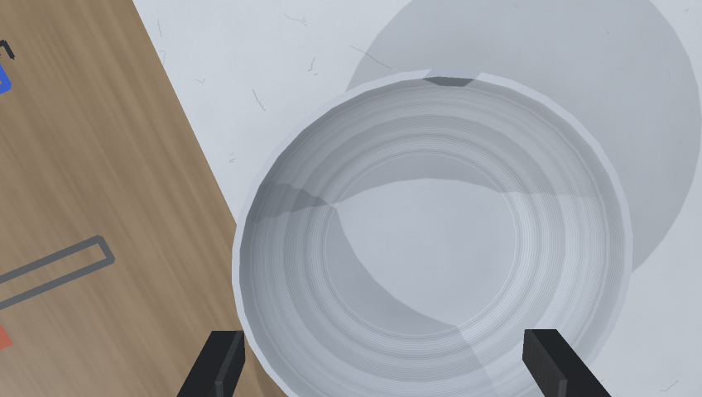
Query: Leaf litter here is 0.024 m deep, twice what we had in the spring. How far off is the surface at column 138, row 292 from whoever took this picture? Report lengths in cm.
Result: 24.6 centimeters
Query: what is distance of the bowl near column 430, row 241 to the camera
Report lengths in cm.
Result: 24 centimeters
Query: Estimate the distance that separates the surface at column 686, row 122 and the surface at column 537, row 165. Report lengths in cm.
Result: 7.7 centimeters
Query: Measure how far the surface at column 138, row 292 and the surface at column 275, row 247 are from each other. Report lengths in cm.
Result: 7.7 centimeters
